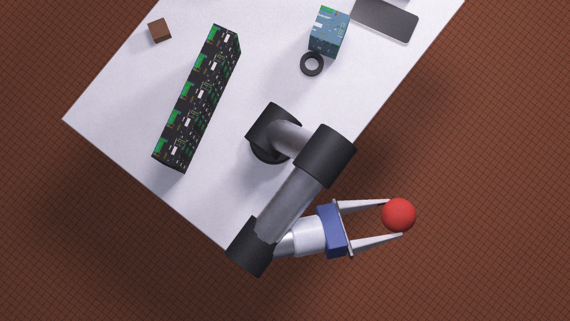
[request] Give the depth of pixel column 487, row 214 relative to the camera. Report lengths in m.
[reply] 2.61 m
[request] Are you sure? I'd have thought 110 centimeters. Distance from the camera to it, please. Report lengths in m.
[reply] 2.61 m
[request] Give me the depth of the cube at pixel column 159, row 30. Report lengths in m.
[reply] 1.92 m
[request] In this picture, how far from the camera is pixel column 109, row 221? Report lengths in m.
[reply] 2.6 m
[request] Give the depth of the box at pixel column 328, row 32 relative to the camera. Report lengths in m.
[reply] 1.82 m
